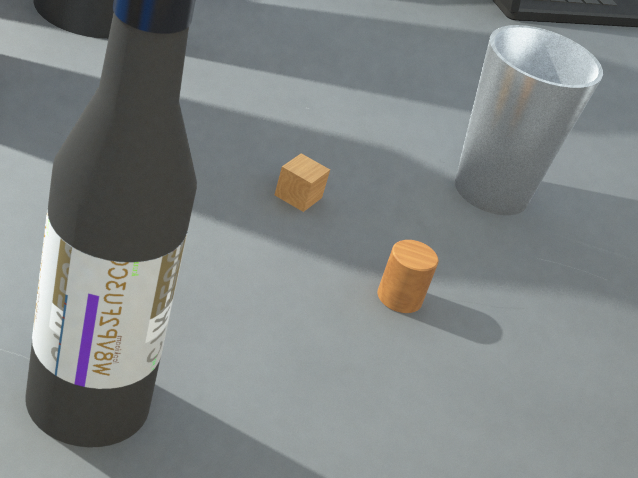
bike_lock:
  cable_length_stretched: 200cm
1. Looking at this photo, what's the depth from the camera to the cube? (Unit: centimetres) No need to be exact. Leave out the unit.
72
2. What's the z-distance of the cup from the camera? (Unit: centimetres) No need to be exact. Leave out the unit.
73
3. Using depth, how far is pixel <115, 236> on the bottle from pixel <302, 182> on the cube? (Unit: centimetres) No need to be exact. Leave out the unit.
27
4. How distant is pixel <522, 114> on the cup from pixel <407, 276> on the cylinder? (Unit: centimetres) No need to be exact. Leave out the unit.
14
